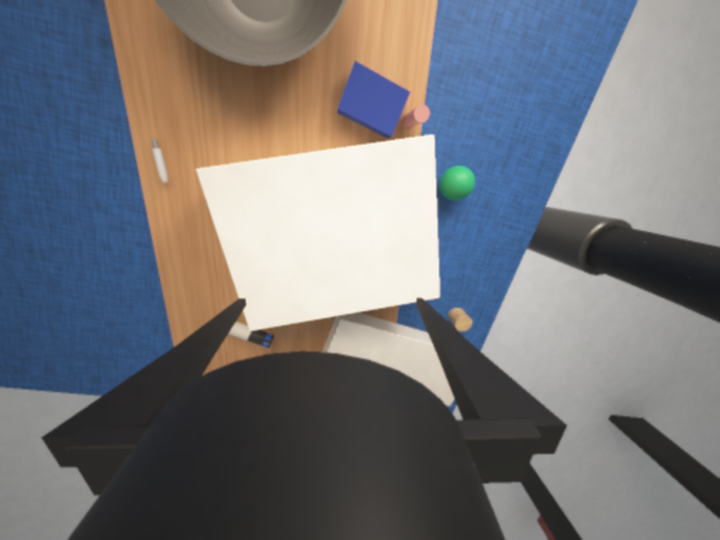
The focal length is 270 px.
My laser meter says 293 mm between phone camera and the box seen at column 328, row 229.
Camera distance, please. 293 mm
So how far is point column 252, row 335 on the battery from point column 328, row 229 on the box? 218 mm
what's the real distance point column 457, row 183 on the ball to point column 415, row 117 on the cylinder 95 mm
